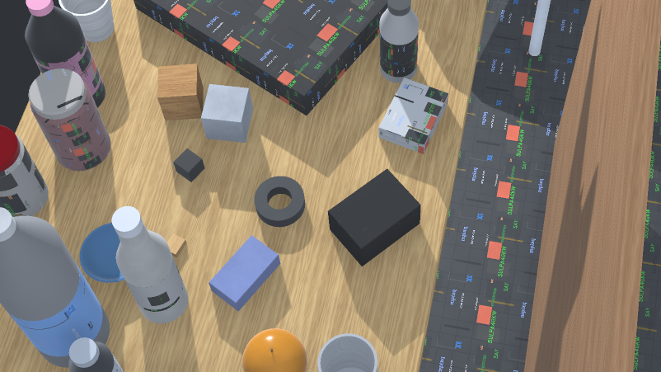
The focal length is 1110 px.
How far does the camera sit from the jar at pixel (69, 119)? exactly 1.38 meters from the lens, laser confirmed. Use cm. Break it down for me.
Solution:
Distance = 138.0 cm (given)
No estimate is needed, so the answer is 138.0 cm.
